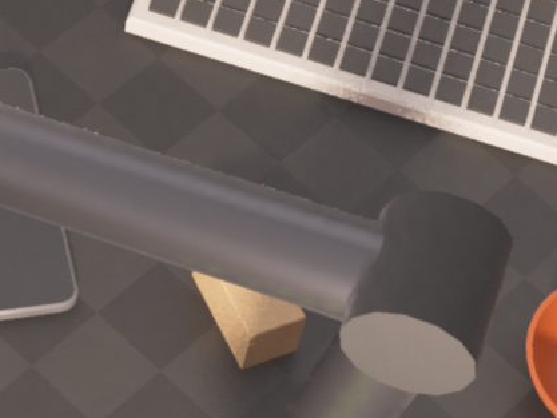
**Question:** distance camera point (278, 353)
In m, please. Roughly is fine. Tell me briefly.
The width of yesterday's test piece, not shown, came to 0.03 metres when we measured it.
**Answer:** It's roughly 1.33 metres from the lens.

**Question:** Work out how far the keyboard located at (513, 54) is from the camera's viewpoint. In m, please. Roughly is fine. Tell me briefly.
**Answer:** 1.44 metres.

